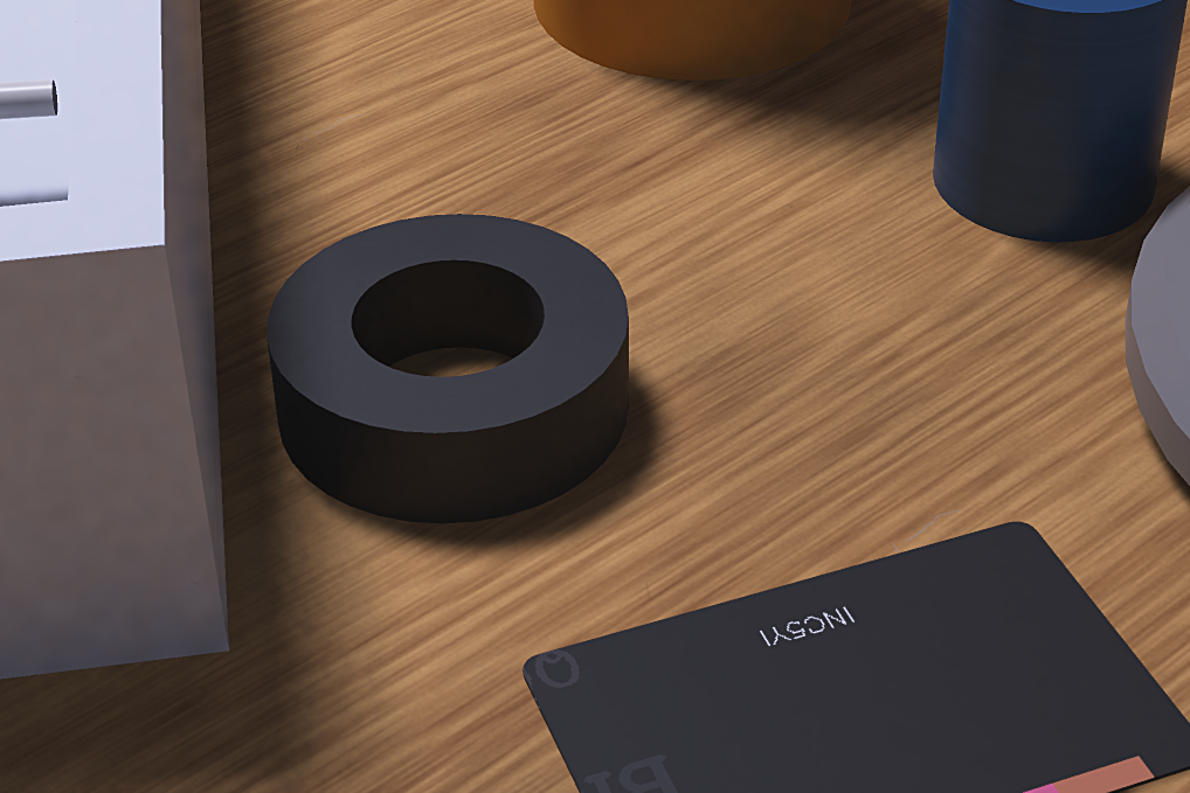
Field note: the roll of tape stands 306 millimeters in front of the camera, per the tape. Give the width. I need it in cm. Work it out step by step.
Distance from the camera = 30.6 cm, as given
Edge pixels: (271, 368), (628, 368)
Apparent span = 628 - 271 = 357 px
Focal length ≈ 2240 px
Actual span = distance from the camera * apparent span / focal length = 30.6 * 357 / 2240 = 4.9 cm
